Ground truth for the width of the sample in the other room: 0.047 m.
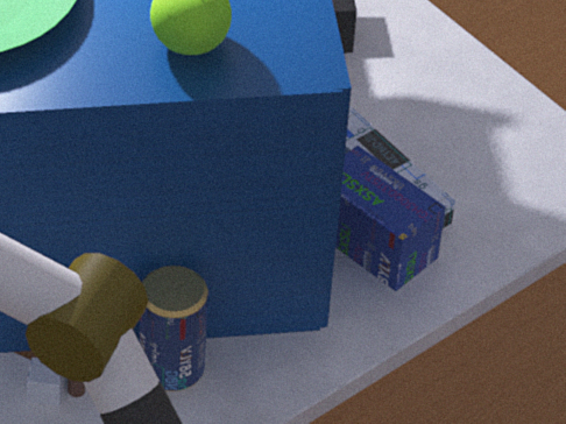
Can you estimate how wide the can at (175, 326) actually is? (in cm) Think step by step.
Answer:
Depth ≈ 223.0 cm
Endpoints: (140, 328), (205, 328)
Span in the image = 205 − 140 = 65 px
Focal length ≈ 2290 px
Physical span = depth × span in the image ÷ focal length = 223.0 × 65 ÷ 2290 = 6.3 cm
